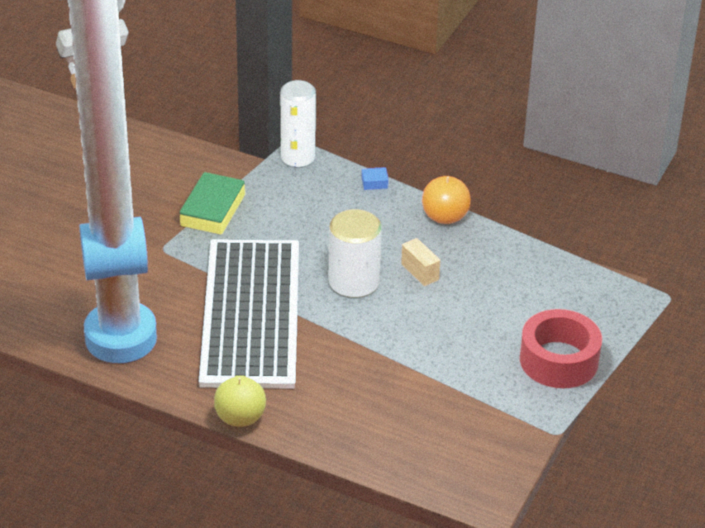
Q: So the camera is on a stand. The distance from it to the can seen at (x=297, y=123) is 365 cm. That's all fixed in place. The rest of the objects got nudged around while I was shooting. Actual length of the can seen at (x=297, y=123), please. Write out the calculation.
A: Distance = 365.0 cm (your figure)
Endpoints: (298, 80), (298, 166)
Size in the image = 166 − 80 = 86 px
Focal length ≈ 1860 px
Physical size = distance × size in the image / focal length = 365.0 × 86 / 1860 = 16.9 cm
